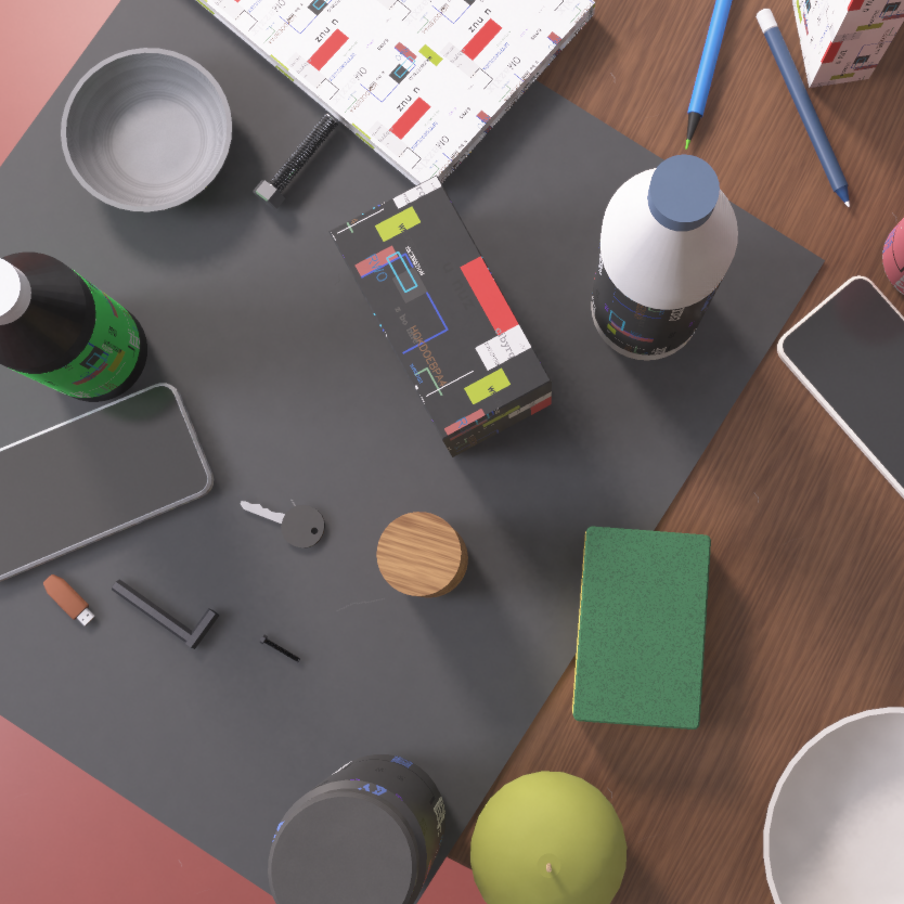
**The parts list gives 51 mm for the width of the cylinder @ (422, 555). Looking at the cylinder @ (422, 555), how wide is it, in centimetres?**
5.1 centimetres

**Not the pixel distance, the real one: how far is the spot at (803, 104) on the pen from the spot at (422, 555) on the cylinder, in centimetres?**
38 centimetres

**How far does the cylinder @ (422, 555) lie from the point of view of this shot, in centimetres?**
71.9 centimetres

